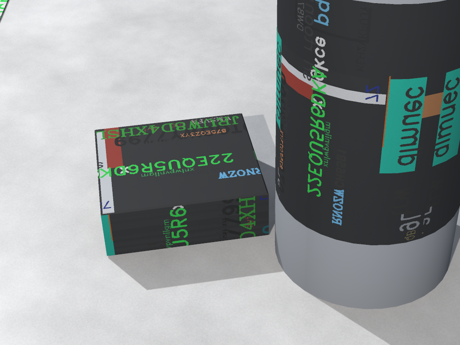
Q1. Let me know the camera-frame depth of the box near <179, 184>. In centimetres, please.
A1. 42.8 cm

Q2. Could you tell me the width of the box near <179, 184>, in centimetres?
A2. 8.3 cm

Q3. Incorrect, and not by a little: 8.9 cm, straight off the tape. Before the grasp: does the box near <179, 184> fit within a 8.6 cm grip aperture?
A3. no

